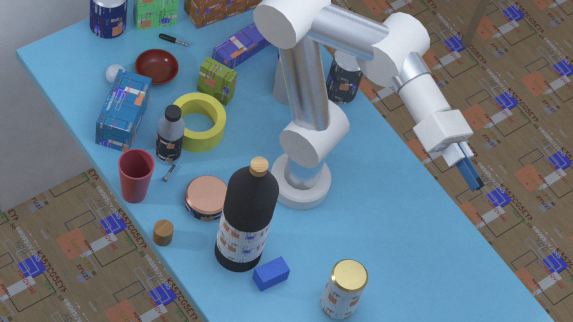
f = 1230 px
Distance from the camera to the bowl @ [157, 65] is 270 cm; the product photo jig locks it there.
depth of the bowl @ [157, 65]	270 cm
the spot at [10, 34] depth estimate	284 cm
